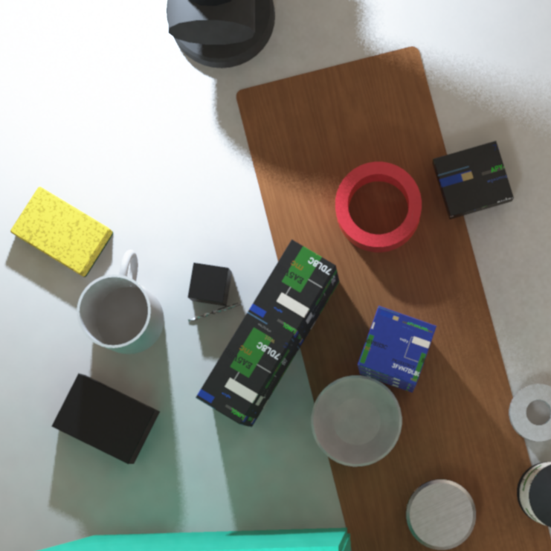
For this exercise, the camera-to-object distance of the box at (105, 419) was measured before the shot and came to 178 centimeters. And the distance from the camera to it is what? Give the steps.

Distance from the camera ≈ 178.0 cm (as stated)
So the depth is 178.0 cm.
